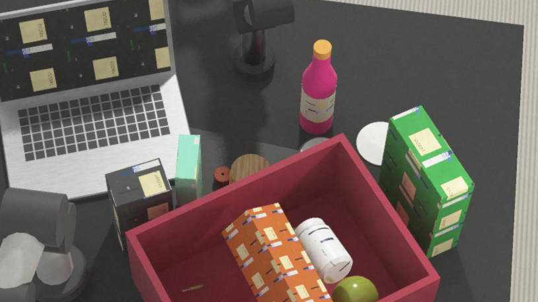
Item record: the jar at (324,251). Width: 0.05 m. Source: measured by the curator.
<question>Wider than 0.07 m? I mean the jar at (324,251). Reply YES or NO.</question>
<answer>NO.</answer>
